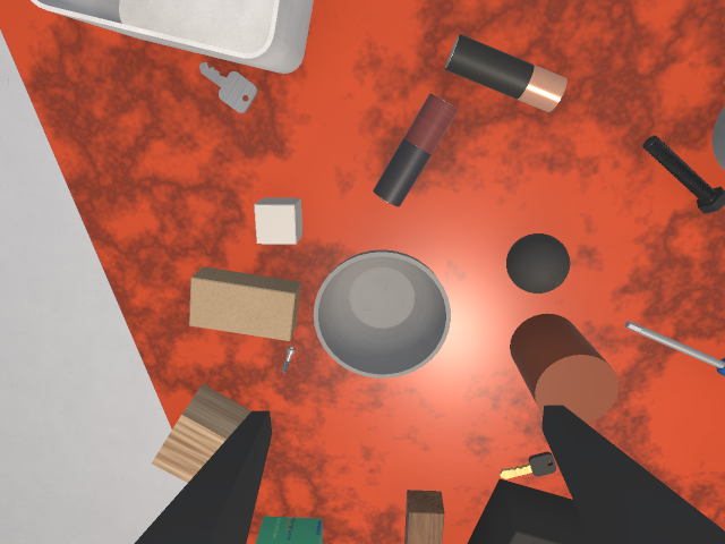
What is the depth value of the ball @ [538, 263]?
~29.5 cm.
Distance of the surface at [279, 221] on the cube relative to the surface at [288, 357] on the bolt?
~11.2 cm.
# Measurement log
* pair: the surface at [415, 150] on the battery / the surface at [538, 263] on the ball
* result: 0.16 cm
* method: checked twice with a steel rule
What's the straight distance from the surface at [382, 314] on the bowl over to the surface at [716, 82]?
~25.9 cm.
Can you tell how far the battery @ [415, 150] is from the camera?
~29.4 cm.
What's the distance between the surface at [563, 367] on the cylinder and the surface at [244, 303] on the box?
~21.1 cm.
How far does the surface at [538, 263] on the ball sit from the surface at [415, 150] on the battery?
0.16 cm can't be right. It looks like about 10.4 cm.
